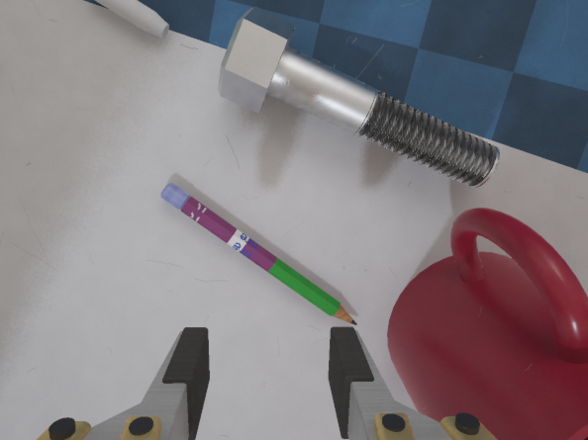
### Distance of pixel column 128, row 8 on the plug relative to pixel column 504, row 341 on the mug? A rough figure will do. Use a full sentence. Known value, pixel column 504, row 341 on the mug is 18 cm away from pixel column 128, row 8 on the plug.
In the real scene, pixel column 504, row 341 on the mug and pixel column 128, row 8 on the plug are separated by 18 cm, point to point.

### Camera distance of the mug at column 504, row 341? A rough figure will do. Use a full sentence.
Seen from the camera, the mug at column 504, row 341 lies at a depth of 13 cm.

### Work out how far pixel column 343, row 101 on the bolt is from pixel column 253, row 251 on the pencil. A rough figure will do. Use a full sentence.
Measured in 3D, the distance from pixel column 343, row 101 on the bolt to pixel column 253, row 251 on the pencil is 8 cm.

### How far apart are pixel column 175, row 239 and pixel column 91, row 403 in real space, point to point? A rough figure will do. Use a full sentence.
A straight line from pixel column 175, row 239 to pixel column 91, row 403 would be 10 cm long.

